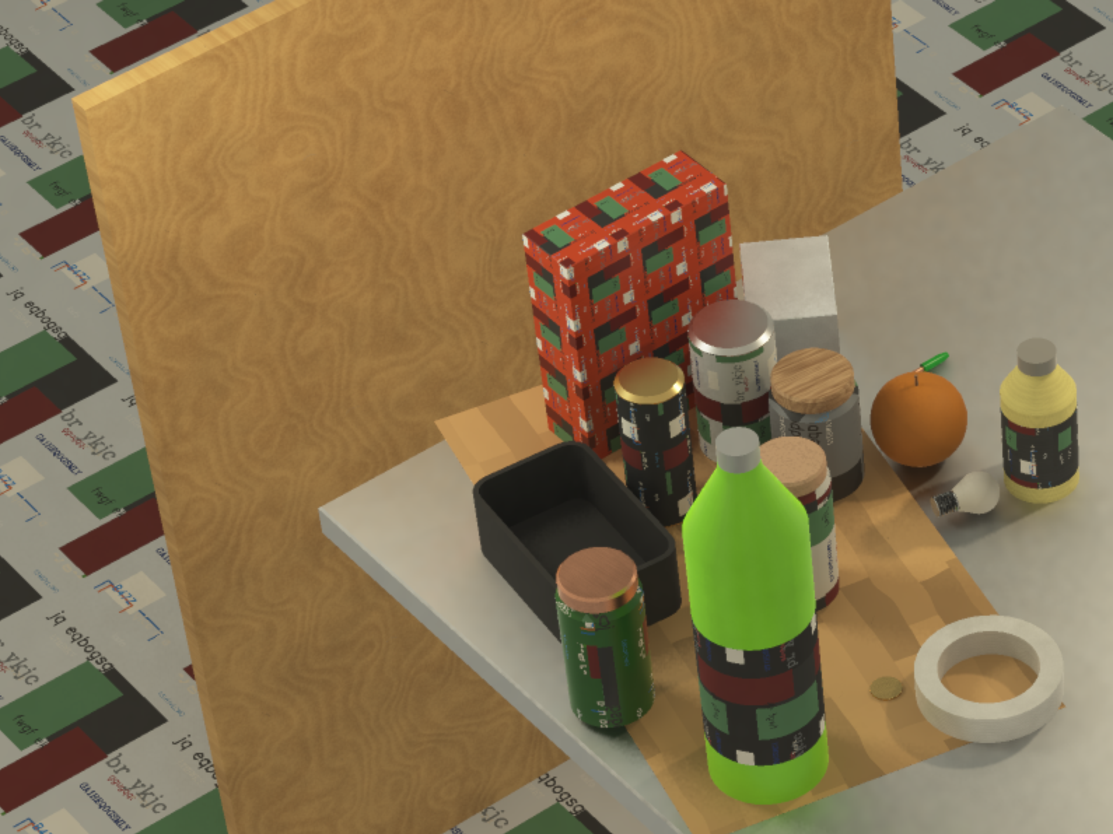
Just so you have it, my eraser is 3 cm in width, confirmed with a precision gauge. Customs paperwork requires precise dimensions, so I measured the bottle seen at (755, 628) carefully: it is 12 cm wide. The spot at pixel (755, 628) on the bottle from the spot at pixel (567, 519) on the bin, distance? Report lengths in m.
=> 0.54 m
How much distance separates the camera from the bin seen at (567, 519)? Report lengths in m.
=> 5.03 m
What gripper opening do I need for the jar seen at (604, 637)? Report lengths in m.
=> 0.09 m
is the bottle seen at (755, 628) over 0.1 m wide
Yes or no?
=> Yes
